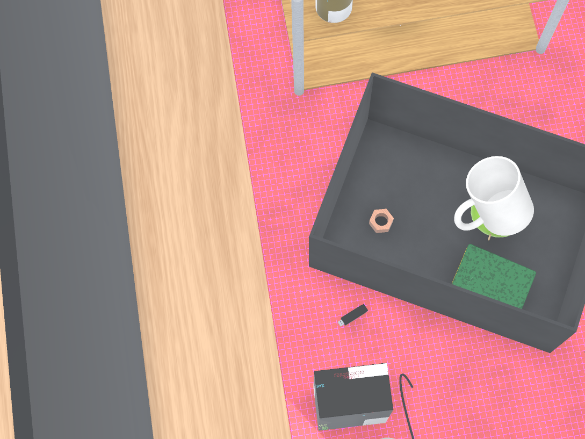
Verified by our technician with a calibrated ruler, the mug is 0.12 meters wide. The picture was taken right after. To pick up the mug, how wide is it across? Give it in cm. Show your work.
Physical size ~ 12.0 cm, as given
So the width is 12.0 cm.
